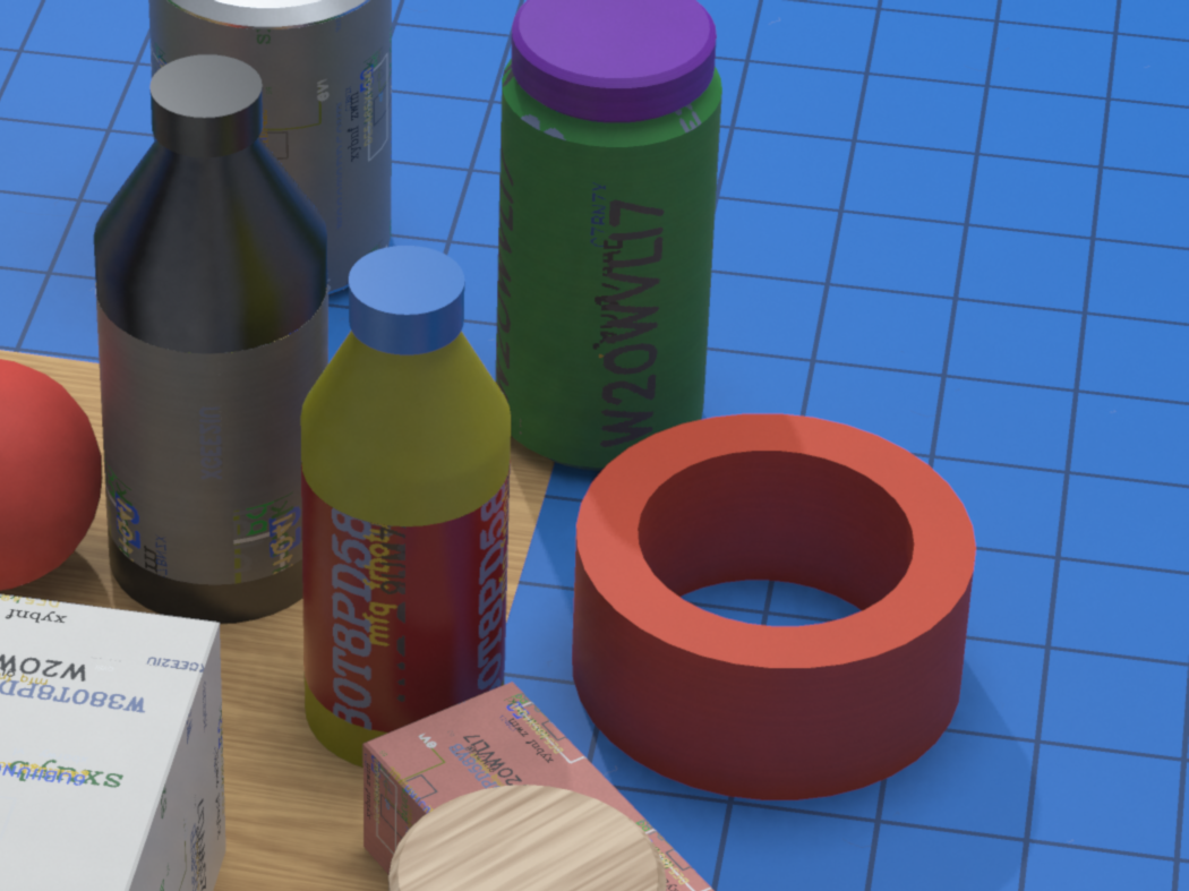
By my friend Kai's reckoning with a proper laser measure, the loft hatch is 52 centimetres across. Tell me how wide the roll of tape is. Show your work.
Distance from the camera ≈ 121.5 cm
Edges: (574, 585), (966, 628)
Apparent span = √((966 − 574)² + (628 − 585)²) = 394 px
Focal length ≈ 4460 px
Real span = distance from the camera × apparent span / focal length = 121.5 × 394 / 4460 = 10.7 cm
